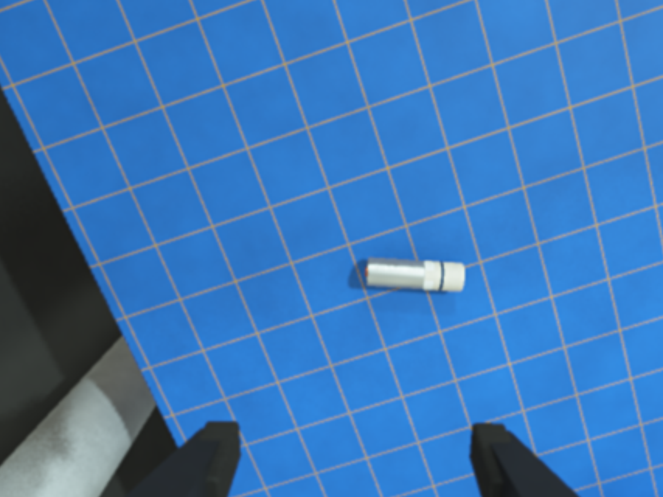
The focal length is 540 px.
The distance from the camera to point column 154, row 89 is 37.6 centimetres.
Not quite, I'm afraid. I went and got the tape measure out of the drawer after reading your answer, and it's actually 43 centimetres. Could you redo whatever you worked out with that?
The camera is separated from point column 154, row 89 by 43 centimetres.
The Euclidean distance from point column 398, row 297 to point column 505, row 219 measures 11.4 centimetres.
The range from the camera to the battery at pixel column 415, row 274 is 44.1 centimetres.
